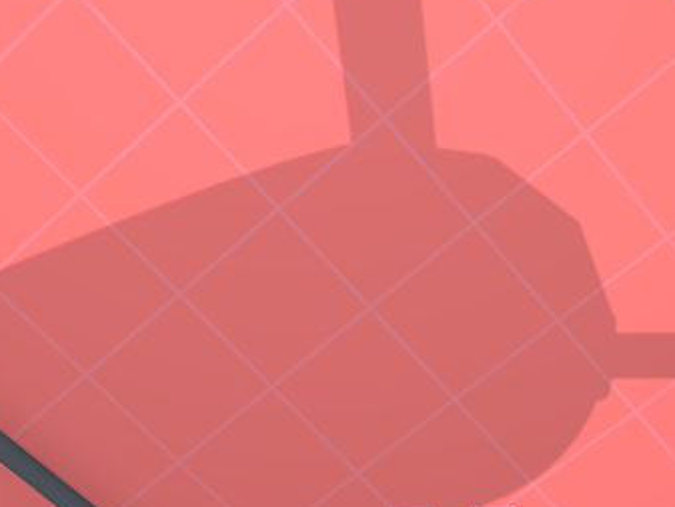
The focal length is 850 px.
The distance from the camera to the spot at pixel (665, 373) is 16.9 cm.
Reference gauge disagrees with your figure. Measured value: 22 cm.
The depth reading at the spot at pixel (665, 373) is 22 cm.
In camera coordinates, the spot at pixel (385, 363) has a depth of 22.4 cm.
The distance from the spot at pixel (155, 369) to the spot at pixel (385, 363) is 6.1 cm.
